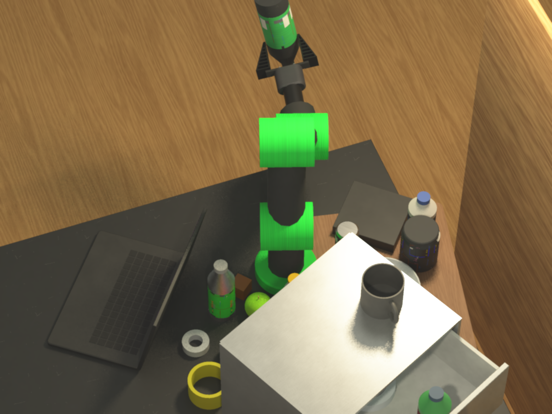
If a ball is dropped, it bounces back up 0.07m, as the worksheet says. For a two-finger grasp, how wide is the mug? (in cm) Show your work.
Distance ≈ 396.9 cm
Edges: (360, 290), (403, 294)
Apparent span = √((403 − 360)² + (294 − 290)²) = 43 px
Focal length ≈ 1970 px
True span = distance × apparent span ÷ focal length = 396.9 × 43 ÷ 1970 = 8.7 cm
